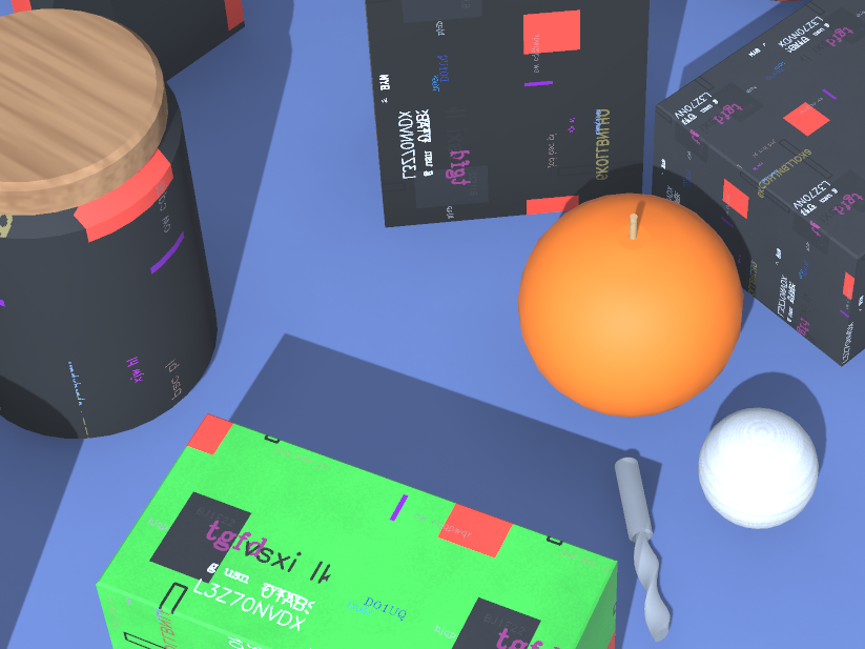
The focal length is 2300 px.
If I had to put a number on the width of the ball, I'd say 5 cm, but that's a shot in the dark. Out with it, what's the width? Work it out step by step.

Depth ≈ 75.4 cm
Endpoints: (704, 494), (810, 441)
Size in pixels = sqrt((810 - 704)^2 + (494 - 441)^2) = 119 px
True size = depth * size in pixels / focal length = 75.4 * 119 / 2300 = 3.9 cm
